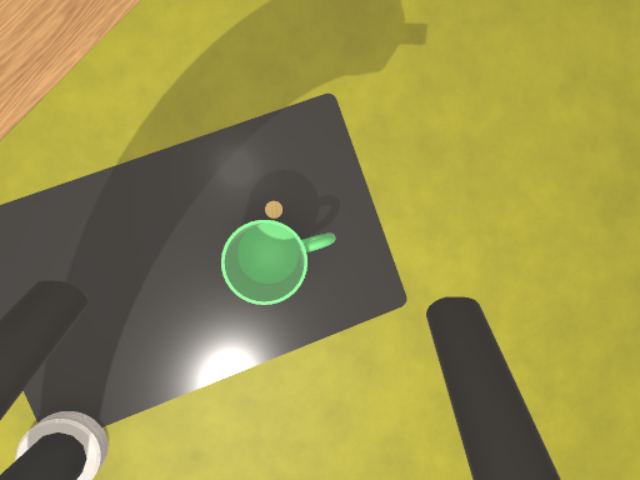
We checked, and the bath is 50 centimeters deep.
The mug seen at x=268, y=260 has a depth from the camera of 44 centimeters.
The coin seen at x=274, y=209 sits 44 centimeters from the camera.
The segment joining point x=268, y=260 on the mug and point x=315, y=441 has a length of 24 centimeters.
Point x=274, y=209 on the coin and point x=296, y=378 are 21 centimeters apart.
